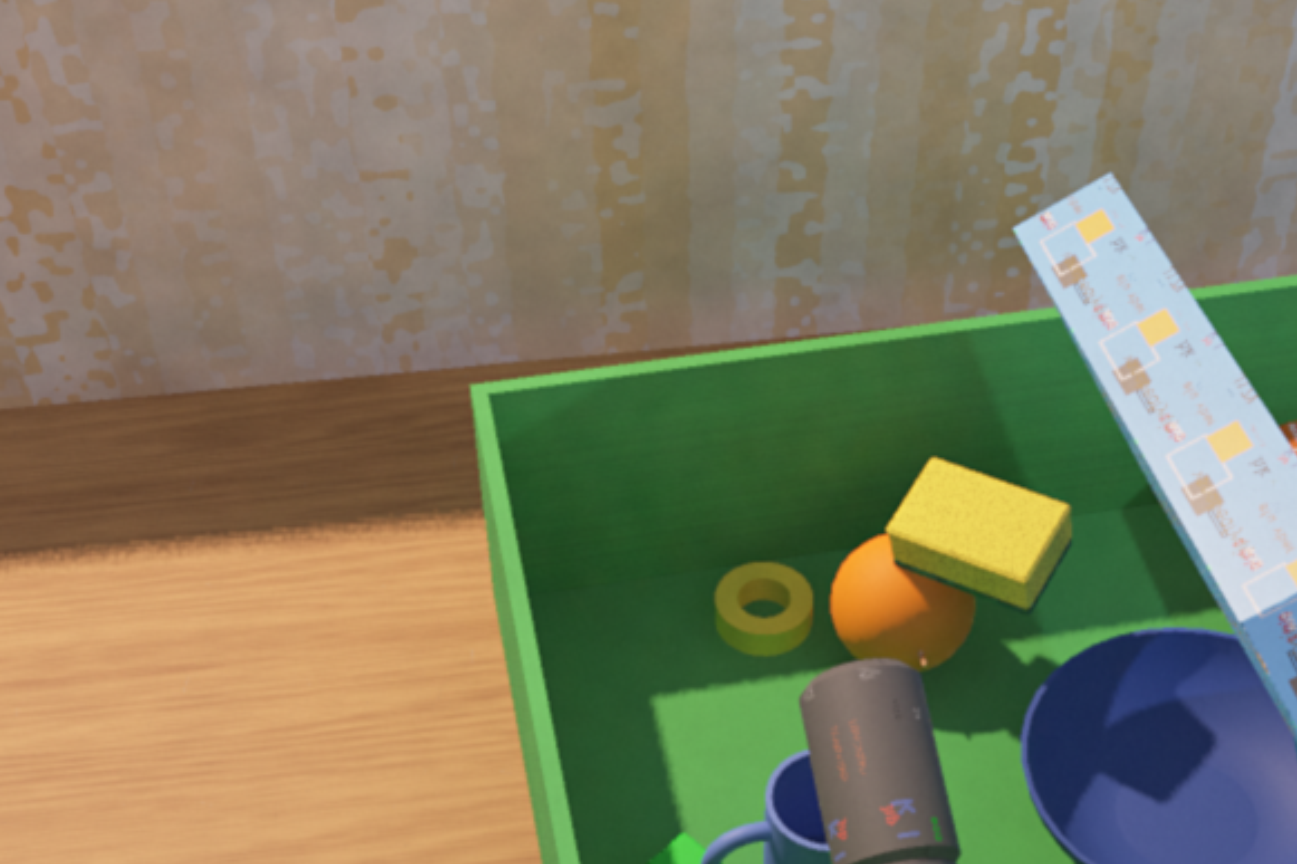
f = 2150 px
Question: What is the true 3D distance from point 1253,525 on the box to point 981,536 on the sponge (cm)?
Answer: The vector from point 1253,525 on the box to point 981,536 on the sponge has a length of 27.3 cm.

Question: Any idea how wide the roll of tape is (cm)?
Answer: In reality, the roll of tape is 5.7 cm wide.

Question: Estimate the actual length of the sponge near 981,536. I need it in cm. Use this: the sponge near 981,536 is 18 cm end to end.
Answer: The span of the sponge near 981,536 along its longest direction is 18 cm.

